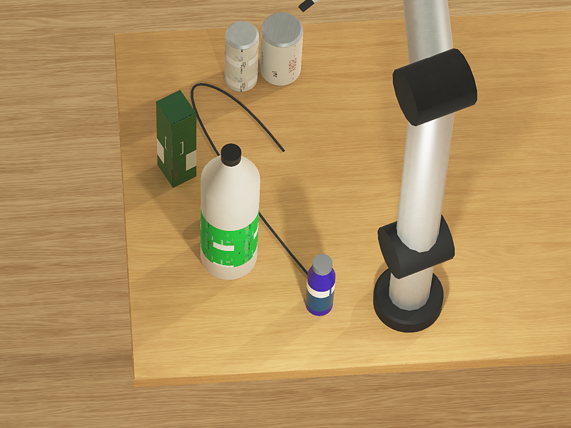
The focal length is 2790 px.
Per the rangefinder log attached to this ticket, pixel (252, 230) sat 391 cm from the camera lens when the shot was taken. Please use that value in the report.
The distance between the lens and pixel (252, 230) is 391 cm.
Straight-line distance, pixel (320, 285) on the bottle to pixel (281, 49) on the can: 39 cm.
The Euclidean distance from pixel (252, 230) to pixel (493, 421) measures 79 cm.
